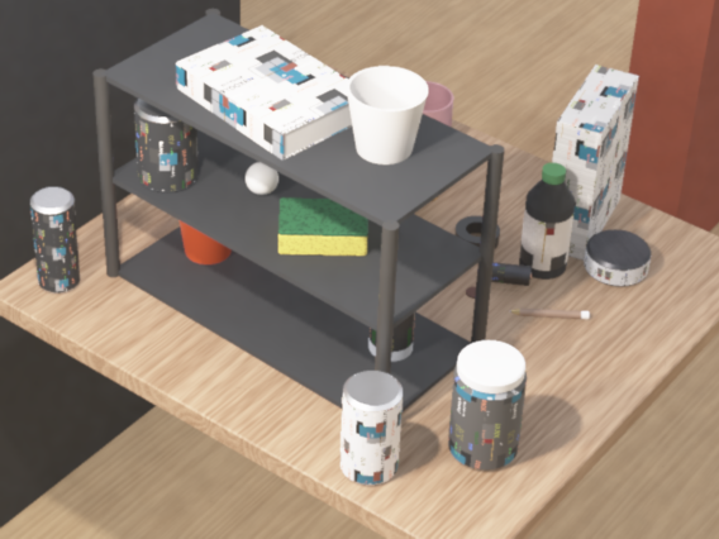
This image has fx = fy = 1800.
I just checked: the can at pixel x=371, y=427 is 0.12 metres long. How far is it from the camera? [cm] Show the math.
True span: about 12.0 cm (given)
Endpoints: (369, 484), (373, 371)
Span in the image = sqrt((373 - 369)^2 + (484 - 371)^2) = 113 px
Distance = focal length * true span / span in the image = 1800 * 12.0 / 113 = 191.2 cm
